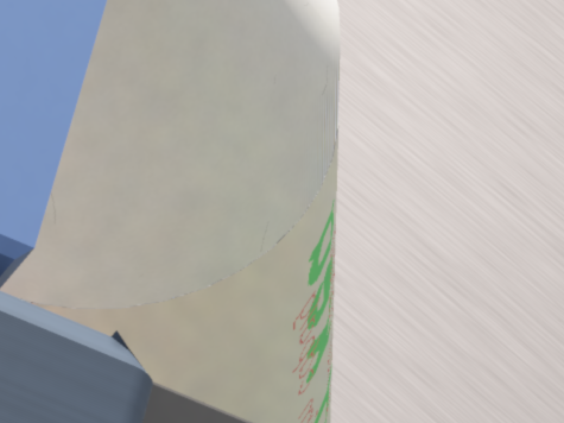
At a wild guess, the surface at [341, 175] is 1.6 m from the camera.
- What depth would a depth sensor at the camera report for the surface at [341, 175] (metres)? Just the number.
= 0.793
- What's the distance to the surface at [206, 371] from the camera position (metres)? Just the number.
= 0.661
